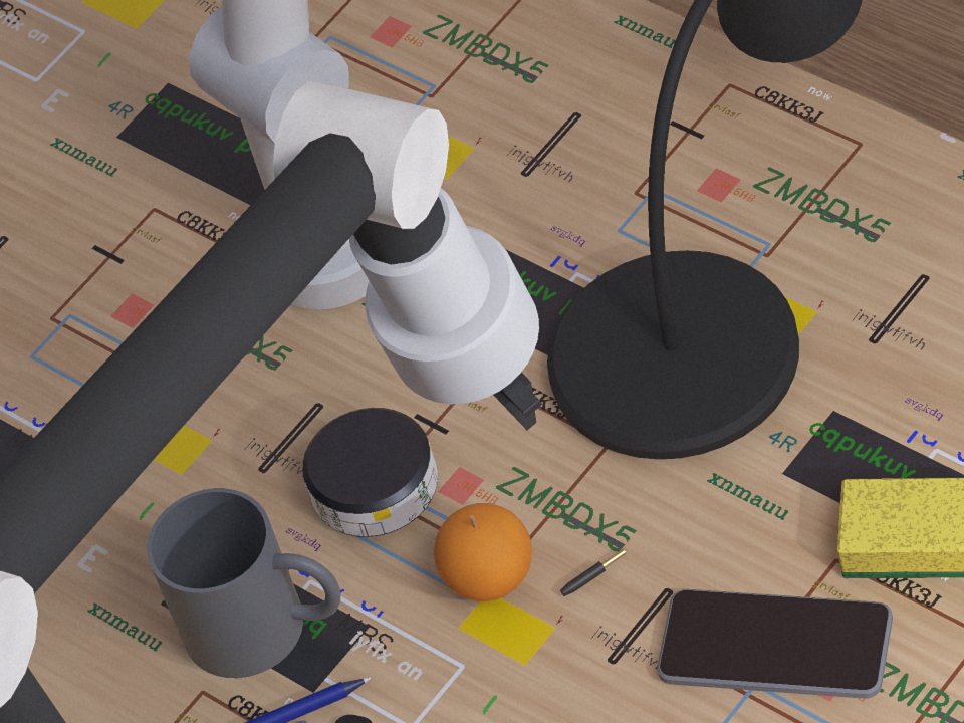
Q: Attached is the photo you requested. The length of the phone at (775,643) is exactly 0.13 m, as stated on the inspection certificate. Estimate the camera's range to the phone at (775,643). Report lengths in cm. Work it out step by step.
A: Physical size: about 13.0 cm (as stated)
Edges: (664, 635), (886, 651)
Size in pixels = sqrt((886 - 664)^2 + (651 - 635)^2) = 223 px
Focal length: about 4040 px
Distance from the camera = focal length * physical size / size in pixels = 4040 * 13.0 / 223 = 235.5 cm
